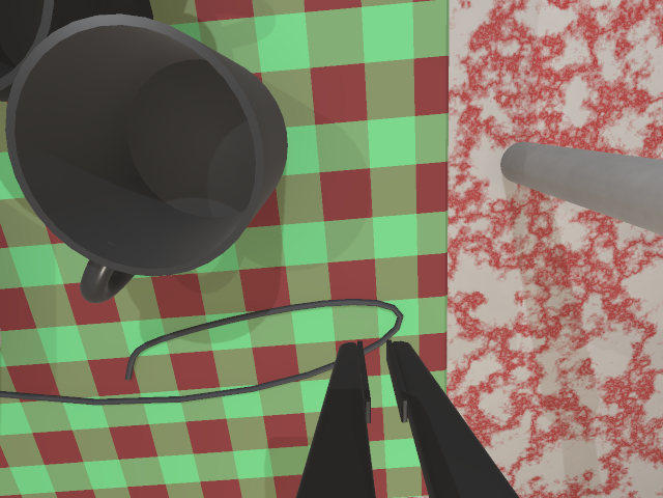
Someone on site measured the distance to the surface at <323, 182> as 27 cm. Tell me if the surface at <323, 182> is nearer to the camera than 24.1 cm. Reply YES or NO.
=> NO
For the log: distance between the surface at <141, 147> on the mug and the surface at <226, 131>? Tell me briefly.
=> 5.6 cm
